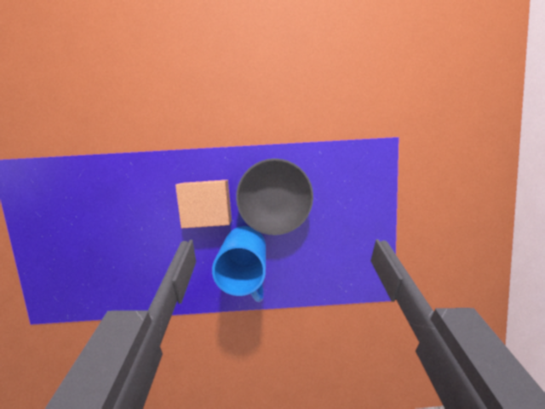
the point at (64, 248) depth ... 45 cm
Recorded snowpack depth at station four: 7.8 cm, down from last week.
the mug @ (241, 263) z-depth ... 46 cm
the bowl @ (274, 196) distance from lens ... 44 cm
